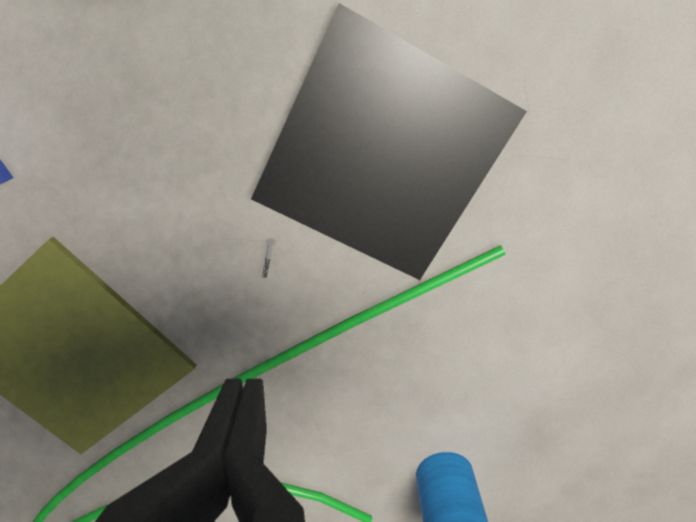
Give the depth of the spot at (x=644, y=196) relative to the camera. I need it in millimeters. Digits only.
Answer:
242
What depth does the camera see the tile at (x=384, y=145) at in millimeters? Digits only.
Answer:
226
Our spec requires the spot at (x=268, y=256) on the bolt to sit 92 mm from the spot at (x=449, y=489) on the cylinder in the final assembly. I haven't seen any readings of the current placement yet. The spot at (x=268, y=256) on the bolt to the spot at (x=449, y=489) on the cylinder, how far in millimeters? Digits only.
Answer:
170
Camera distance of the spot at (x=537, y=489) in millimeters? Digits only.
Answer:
320
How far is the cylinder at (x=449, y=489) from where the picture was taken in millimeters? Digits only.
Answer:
282
